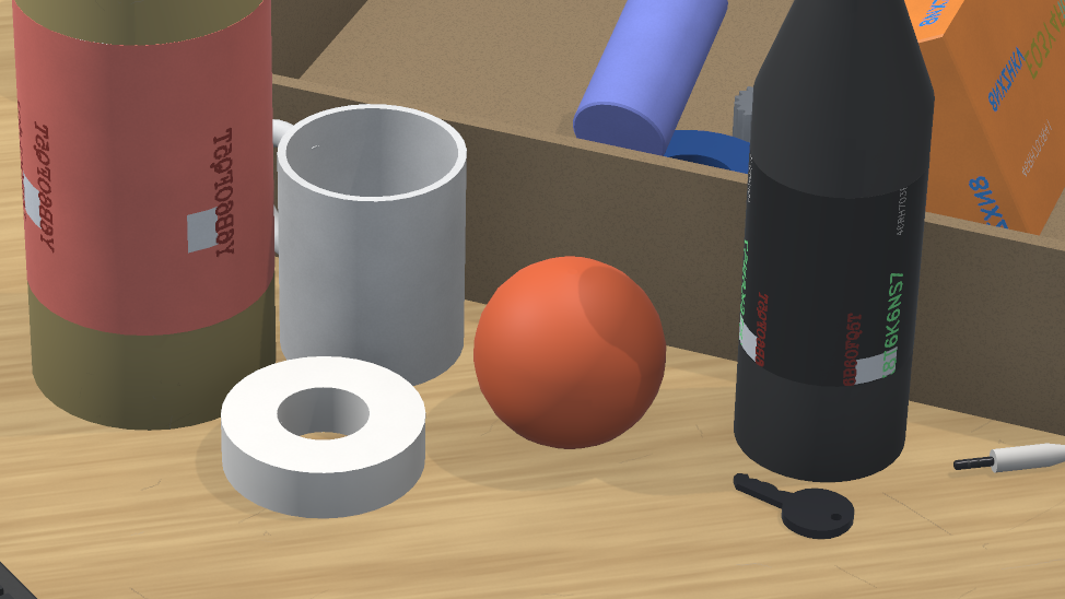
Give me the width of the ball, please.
0.2 ft
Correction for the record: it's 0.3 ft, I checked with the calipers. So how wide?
0.3 ft
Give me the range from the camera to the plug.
6.3 ft
